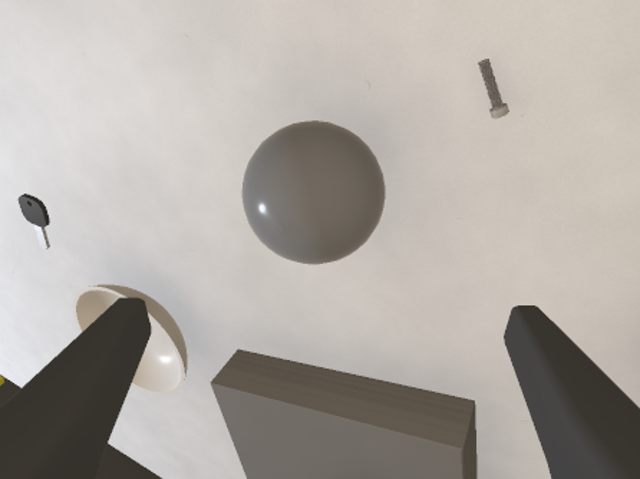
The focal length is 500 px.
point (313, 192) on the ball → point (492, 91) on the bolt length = 7.2 cm
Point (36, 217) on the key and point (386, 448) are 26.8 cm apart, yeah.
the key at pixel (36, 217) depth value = 33.5 cm
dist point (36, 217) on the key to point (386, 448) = 26.8 cm
